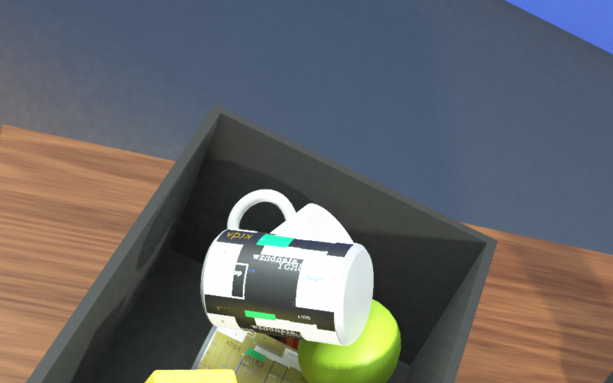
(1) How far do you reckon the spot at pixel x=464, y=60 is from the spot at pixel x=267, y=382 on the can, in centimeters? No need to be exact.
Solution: approximately 219 centimetres
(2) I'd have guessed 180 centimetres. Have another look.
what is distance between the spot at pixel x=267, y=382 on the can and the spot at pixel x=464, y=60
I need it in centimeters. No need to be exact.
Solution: approximately 219 centimetres
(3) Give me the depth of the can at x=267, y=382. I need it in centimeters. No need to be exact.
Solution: approximately 99 centimetres
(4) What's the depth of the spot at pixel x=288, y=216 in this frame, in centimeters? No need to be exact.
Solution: approximately 103 centimetres
